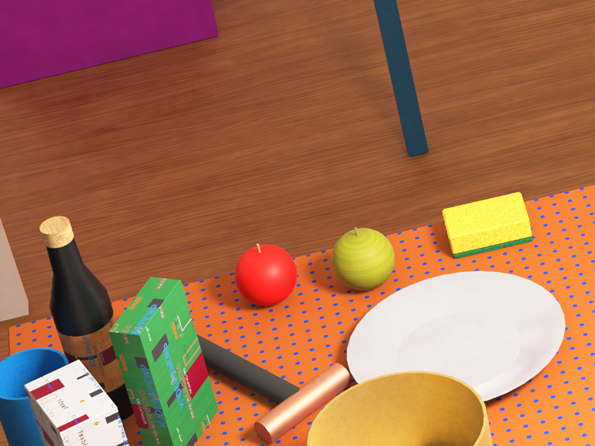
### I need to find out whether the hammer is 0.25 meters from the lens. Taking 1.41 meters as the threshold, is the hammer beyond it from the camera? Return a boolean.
True

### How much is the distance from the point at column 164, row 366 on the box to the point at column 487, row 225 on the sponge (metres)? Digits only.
0.42

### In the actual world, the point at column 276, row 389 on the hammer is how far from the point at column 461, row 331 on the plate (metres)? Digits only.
0.2

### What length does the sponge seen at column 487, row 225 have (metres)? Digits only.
0.09

